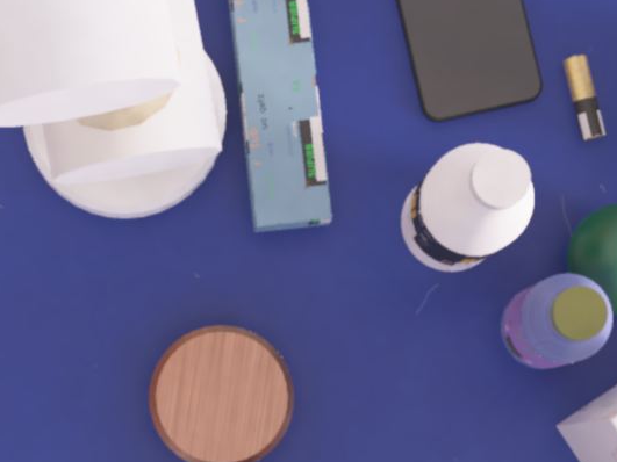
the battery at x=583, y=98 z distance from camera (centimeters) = 154.1
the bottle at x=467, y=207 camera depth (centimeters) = 135.9
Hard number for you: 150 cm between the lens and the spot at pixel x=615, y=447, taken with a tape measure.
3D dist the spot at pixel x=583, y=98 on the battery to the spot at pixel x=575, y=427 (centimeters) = 22.2
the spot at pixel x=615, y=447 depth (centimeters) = 150
